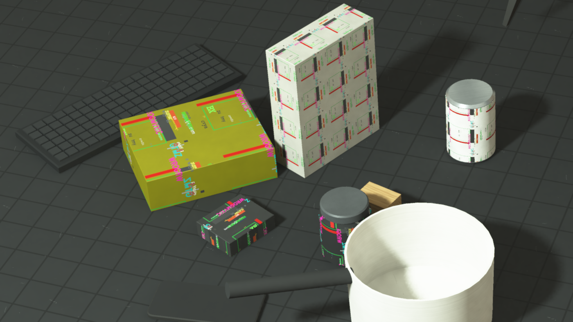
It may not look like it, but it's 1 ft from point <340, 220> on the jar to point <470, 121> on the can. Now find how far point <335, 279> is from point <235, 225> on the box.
Straight line: 1 ft.
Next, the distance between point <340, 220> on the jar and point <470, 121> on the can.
I get 1 ft.
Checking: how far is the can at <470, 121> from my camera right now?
The camera is 8.8 ft from the can at <470, 121>.
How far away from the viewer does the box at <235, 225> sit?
The camera is 8.6 ft from the box at <235, 225>.
